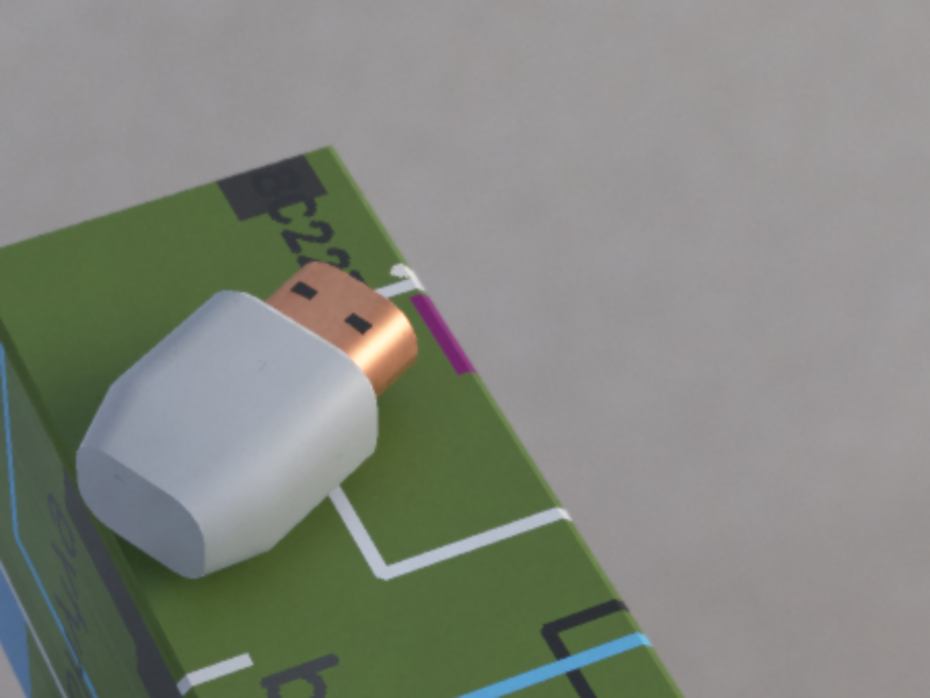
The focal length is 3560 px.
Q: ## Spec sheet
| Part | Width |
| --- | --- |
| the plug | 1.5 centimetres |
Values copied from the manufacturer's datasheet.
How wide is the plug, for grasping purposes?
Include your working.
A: Physical size ≈ 1.5 cm (as stated)
Answer: 1.5 cm
